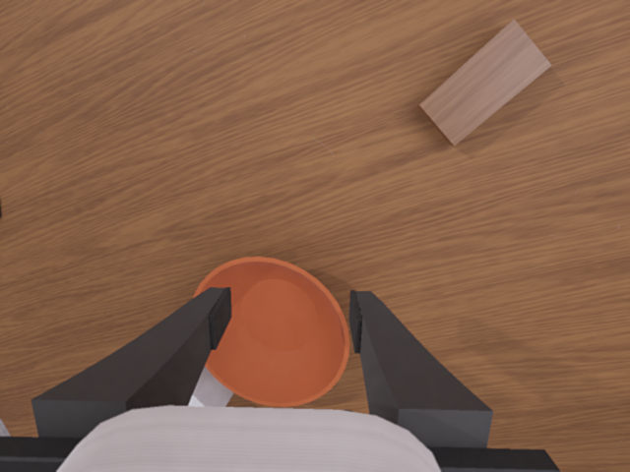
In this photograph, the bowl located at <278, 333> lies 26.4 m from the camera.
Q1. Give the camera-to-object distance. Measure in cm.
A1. It looks closer to 26.4 cm, so I'd double-check that 26.4 m.

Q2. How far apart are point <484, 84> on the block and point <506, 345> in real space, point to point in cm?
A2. 16.3 cm

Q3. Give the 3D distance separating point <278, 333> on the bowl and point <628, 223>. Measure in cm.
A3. 22.6 cm

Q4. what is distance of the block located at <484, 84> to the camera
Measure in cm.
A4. 18.3 cm

